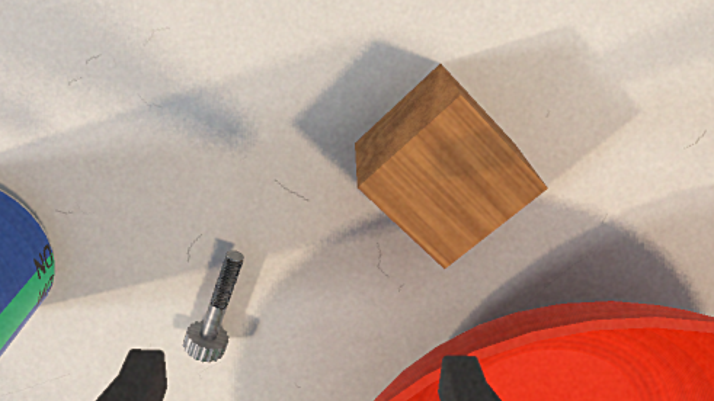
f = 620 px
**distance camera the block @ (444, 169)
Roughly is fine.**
0.15 metres

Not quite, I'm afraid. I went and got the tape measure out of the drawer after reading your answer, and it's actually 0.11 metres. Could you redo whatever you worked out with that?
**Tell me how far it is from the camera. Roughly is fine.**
0.11 metres

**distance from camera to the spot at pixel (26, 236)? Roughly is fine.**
0.13 metres

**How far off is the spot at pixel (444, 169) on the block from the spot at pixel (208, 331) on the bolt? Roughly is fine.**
0.07 metres

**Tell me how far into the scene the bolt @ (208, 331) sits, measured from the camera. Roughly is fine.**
0.14 metres

